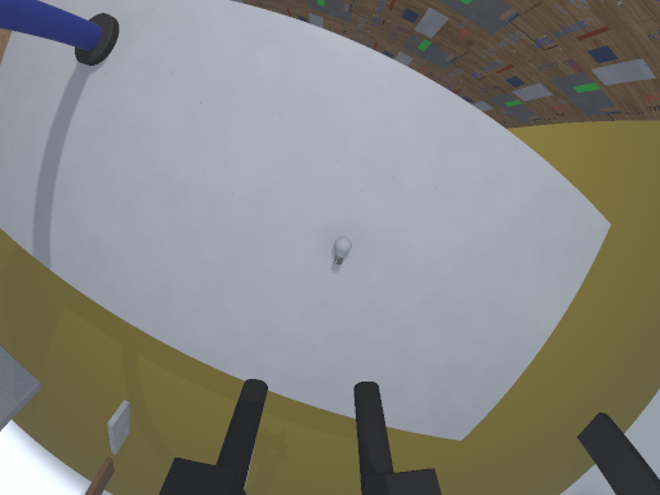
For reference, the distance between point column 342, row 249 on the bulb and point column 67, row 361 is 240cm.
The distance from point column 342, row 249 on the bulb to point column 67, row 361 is 240cm.
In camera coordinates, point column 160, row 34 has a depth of 30.9cm.
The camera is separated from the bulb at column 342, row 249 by 37.6cm.
